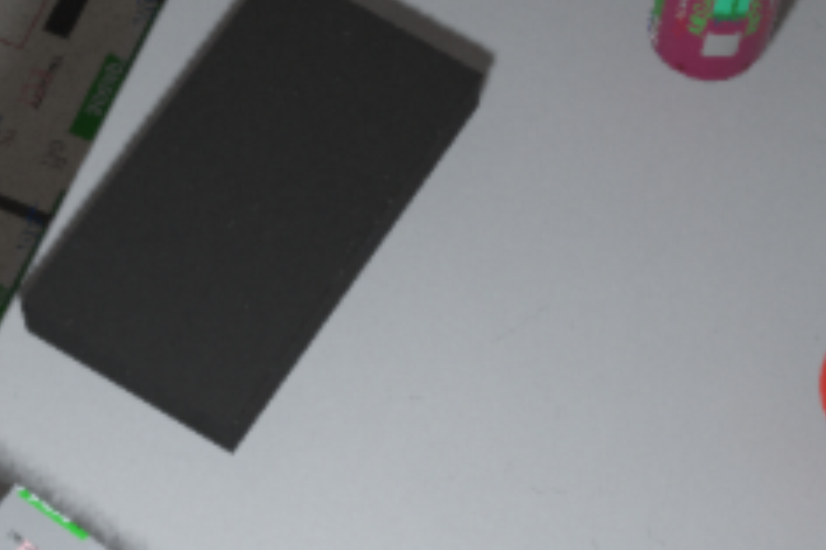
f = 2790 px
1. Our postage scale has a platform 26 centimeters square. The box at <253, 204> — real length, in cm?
The true length of the box at <253, 204>, not its pixel size, is 25 centimeters.
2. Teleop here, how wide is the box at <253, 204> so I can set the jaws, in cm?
For the box at <253, 204>, the width is 14 centimeters.
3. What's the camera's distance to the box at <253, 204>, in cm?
In camera coordinates, the box at <253, 204> has a depth of 145 centimeters.
